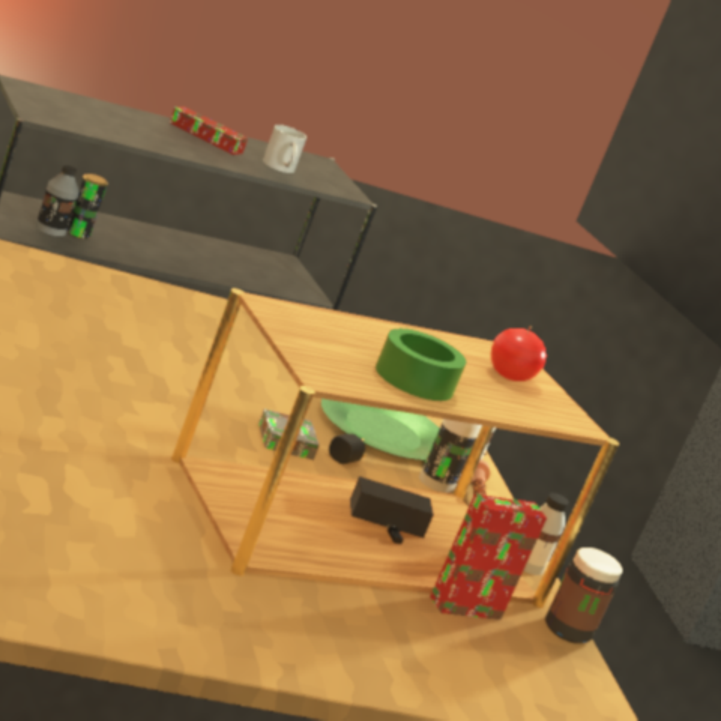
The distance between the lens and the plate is 2.67 meters.
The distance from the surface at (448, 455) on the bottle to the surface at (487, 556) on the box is 0.36 meters.
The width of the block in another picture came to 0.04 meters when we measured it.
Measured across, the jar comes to 0.06 meters.
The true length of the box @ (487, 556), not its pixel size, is 0.17 meters.
